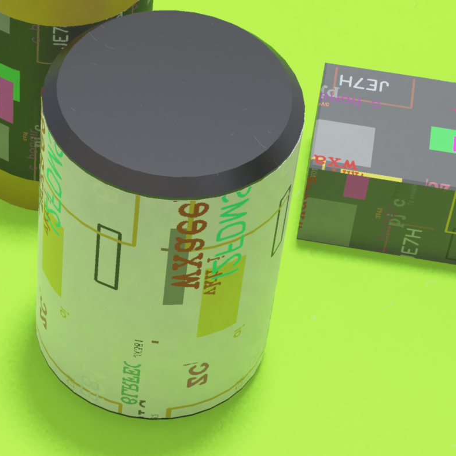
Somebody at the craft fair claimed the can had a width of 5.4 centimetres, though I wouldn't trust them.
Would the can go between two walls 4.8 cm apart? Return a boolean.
false
